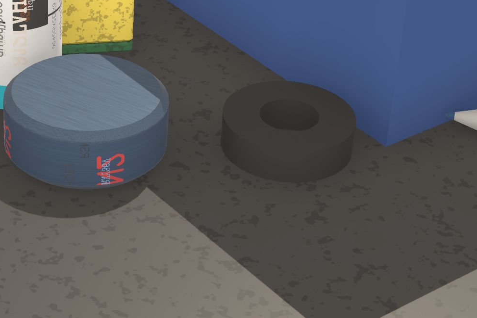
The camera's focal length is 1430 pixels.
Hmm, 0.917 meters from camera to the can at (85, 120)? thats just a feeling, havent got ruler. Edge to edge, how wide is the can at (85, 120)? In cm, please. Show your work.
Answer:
Distance from the camera ≈ 73.0 cm
Edges: (3, 121), (168, 121)
Size in pixels = 168 - 3 = 165 px
True size = distance from the camera * size in pixels / focal length = 73.0 * 165 / 1430 = 8.4 cm
